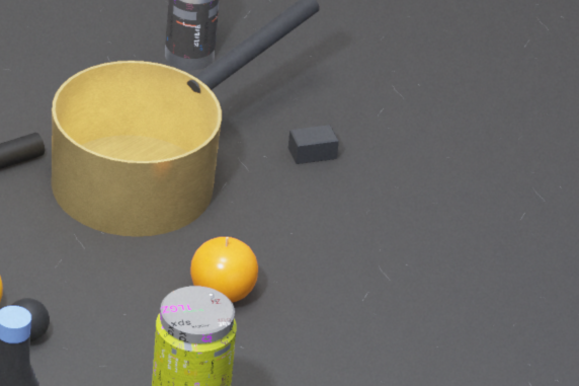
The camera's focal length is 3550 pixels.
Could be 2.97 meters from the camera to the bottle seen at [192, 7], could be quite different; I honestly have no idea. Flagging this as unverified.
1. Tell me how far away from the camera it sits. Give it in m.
3.73 meters.
